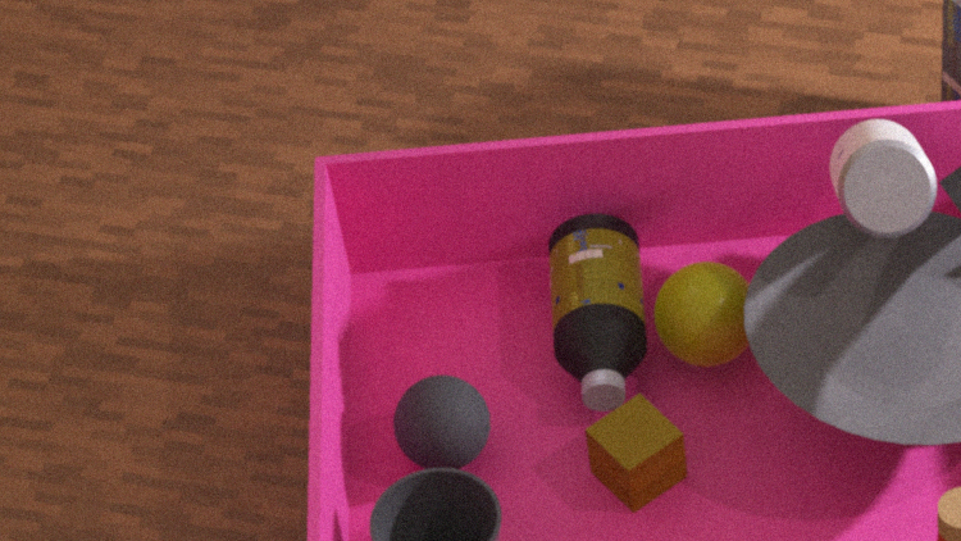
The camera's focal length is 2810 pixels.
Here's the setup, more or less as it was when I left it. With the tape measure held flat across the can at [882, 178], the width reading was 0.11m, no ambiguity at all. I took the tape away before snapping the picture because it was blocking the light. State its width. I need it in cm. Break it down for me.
Actual size = 11.0 cm (given)
No estimate is needed, so the answer is 11.0 cm.
